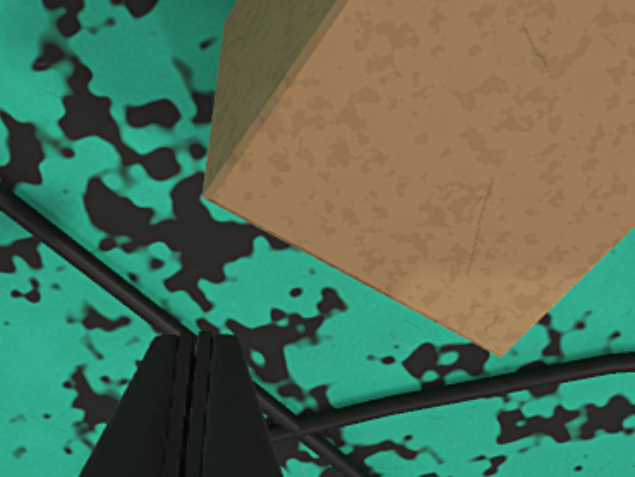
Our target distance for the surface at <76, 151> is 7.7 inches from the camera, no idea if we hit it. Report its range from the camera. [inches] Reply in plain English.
The depth of the surface at <76, 151> is 6.1 inches.
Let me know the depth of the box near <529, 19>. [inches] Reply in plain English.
The distance from the camera to the box near <529, 19> is 3.3 inches.
